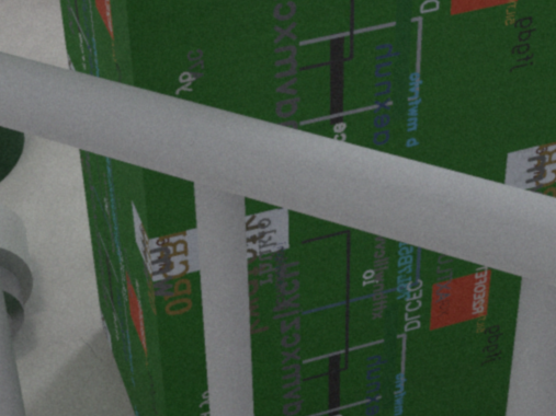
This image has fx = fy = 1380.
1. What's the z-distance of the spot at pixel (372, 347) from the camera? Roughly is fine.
27 cm
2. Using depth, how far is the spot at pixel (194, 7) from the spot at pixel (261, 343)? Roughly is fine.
7 cm
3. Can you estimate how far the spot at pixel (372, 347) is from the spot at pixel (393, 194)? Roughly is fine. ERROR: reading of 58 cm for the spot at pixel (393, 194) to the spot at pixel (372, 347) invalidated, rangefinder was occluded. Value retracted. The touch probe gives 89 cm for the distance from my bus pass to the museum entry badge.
10 cm
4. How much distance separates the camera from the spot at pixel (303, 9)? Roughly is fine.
21 cm
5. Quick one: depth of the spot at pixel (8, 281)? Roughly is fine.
31 cm
